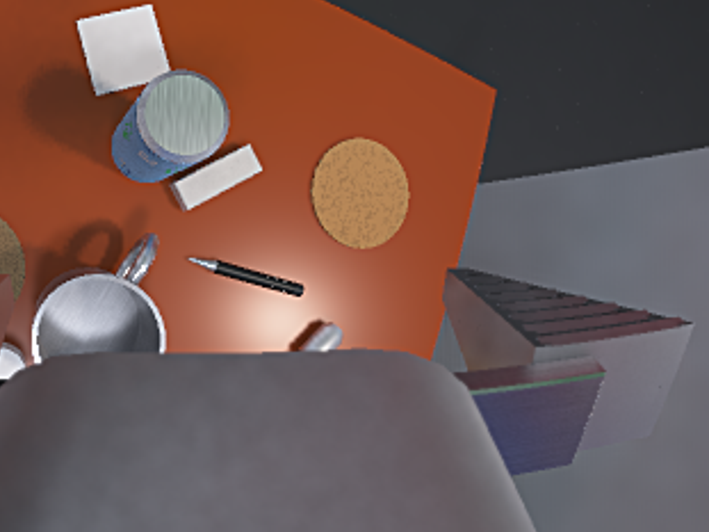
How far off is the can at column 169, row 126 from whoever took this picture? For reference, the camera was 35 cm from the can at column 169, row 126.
35 cm
